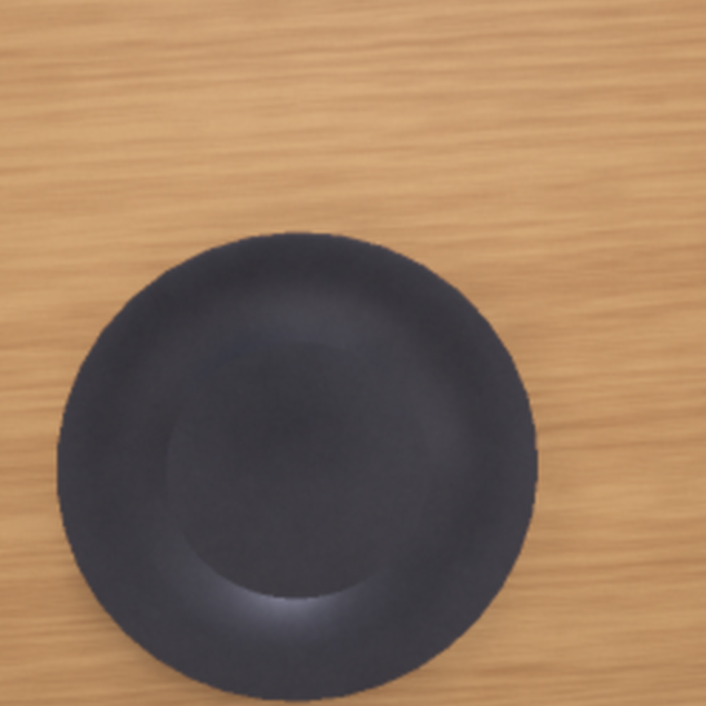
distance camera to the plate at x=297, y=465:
31.9 centimetres
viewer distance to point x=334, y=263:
30.5 centimetres
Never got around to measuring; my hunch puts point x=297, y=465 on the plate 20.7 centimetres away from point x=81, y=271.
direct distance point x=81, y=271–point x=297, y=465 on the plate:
11.6 centimetres
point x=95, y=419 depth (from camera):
29.8 centimetres
